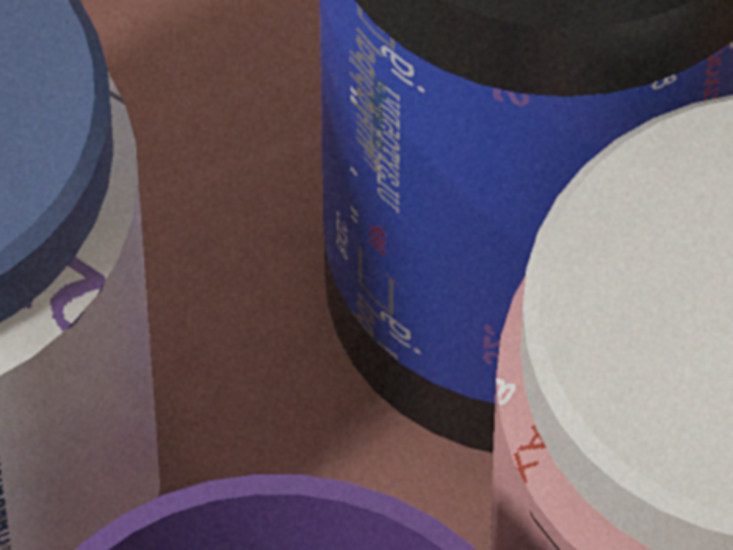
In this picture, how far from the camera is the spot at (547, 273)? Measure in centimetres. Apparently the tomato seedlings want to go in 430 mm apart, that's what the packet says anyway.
65.5 cm.
